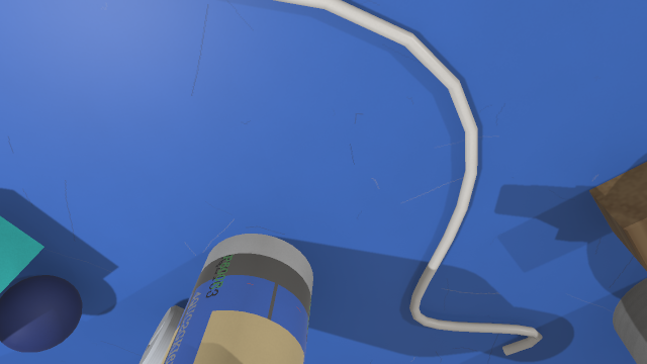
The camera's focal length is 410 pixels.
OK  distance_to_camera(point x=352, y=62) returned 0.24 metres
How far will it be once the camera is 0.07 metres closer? Going by the figure you gave, it's 0.17 metres.
